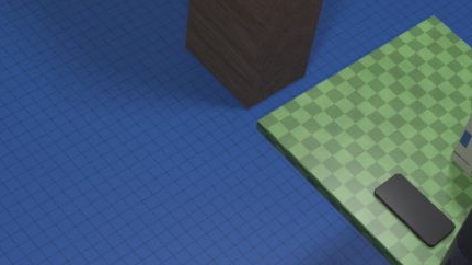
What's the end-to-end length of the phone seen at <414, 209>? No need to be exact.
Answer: Somewhere around 16 cm.
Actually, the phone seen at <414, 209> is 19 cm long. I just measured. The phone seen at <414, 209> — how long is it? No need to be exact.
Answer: 19 cm.
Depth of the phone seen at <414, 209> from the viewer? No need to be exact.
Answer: The depth is 213 cm.
